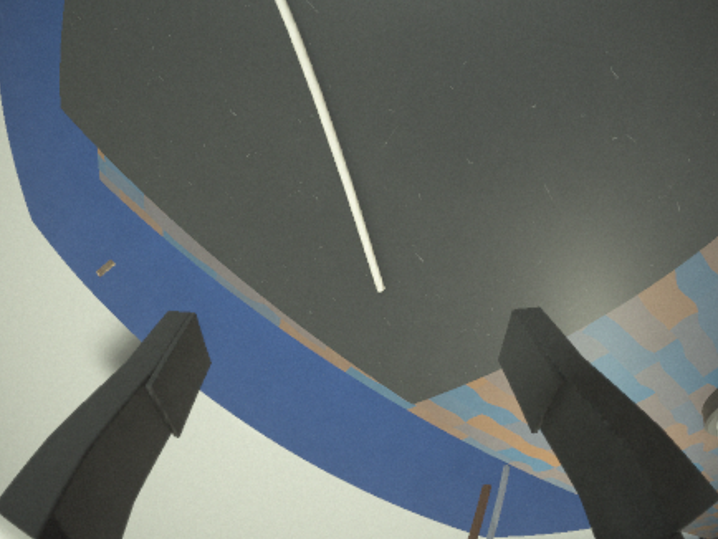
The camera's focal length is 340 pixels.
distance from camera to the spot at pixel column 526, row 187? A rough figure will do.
16cm

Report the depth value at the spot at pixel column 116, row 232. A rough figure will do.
226cm

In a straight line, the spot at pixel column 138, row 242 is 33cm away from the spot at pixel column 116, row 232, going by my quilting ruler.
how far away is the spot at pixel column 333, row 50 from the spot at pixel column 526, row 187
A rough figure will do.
12cm

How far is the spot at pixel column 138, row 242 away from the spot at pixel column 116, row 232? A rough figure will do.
33cm

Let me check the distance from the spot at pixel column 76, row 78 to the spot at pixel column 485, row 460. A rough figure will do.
282cm

